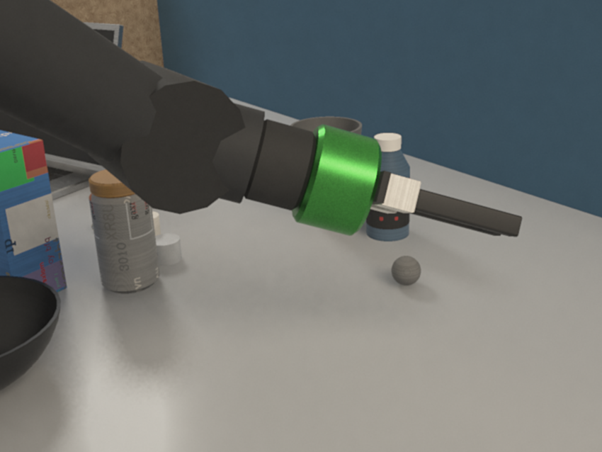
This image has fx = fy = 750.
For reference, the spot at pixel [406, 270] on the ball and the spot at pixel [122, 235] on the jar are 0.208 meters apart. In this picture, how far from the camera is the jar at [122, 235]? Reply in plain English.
Depth: 0.546 meters.

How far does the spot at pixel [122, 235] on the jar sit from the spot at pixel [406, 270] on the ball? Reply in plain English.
From what you told me, 0.208 meters.

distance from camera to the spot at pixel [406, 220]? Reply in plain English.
The camera is 0.637 meters from the spot at pixel [406, 220].

